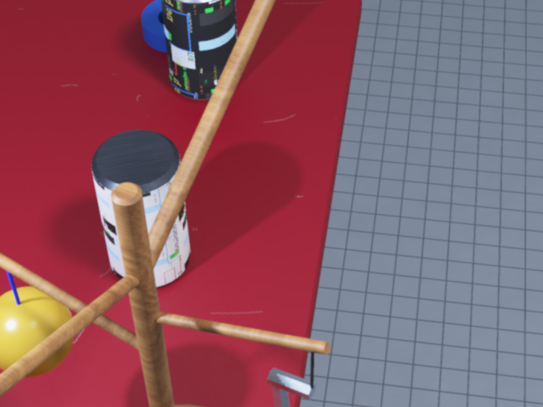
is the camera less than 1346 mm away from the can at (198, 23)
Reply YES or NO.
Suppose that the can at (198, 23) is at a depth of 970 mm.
YES
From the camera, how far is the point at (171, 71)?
about 1036 mm
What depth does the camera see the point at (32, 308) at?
about 677 mm
